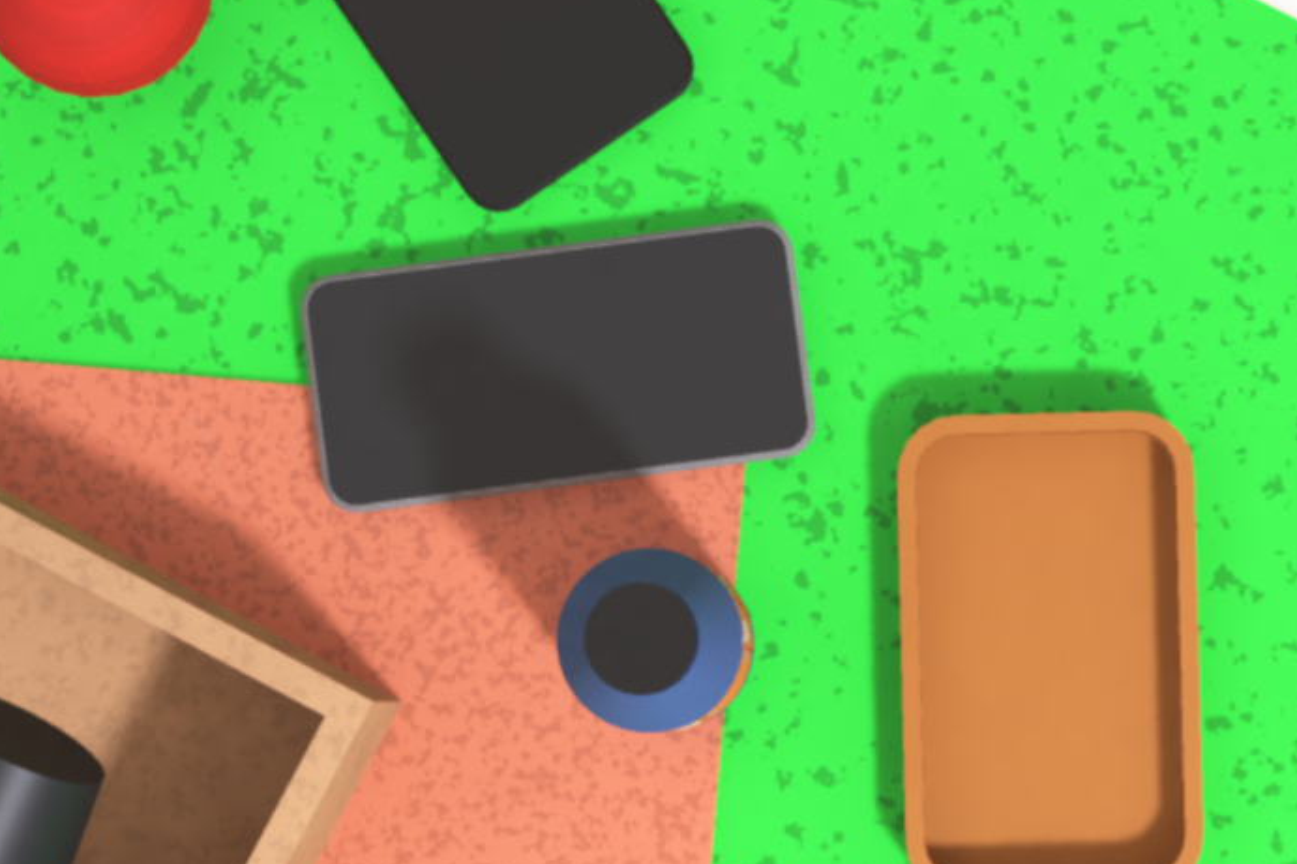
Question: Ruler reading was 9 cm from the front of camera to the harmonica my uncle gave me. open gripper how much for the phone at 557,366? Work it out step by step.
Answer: Distance from the camera ~ 151.7 cm
Edge pixels: (542, 249), (573, 485)
Size in pixels = sqrt((573 - 542)**2 + (485 - 249)**2) = 238 px
Focal length ~ 5280 px
True size = distance from the camera * size in pixels / focal length = 151.7 * 238 / 5280 = 6.8 cm
